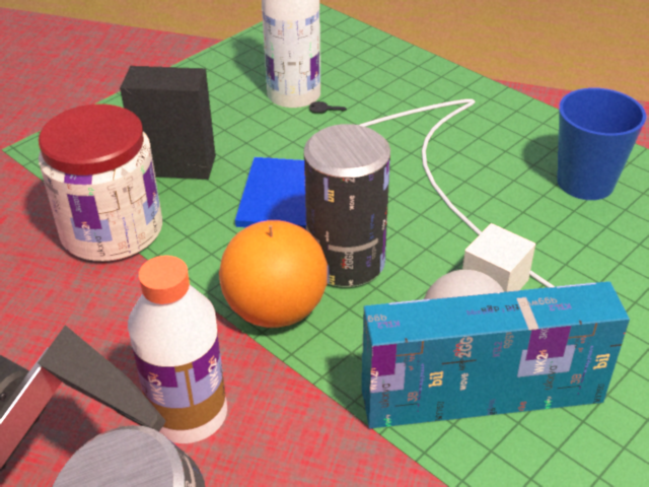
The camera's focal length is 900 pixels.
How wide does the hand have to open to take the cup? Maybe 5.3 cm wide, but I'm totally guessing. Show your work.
Distance from the camera ~ 79.2 cm
Edge pixels: (558, 143), (633, 145)
Apparent size = sqrt((633 - 558)**2 + (145 - 143)**2) = 75 px
Physical size = distance from the camera * apparent size / focal length = 79.2 * 75 / 900 = 6.6 cm
